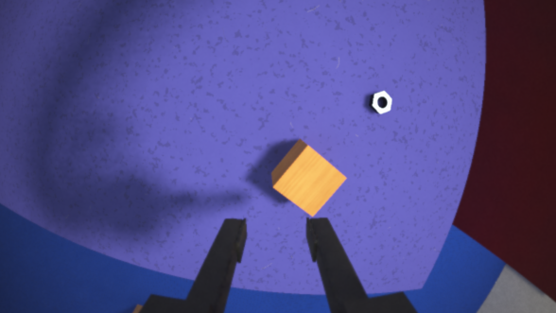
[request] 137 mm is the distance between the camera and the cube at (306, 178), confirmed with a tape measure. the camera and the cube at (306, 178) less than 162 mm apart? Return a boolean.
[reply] true
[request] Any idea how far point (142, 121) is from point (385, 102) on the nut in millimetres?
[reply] 178 mm
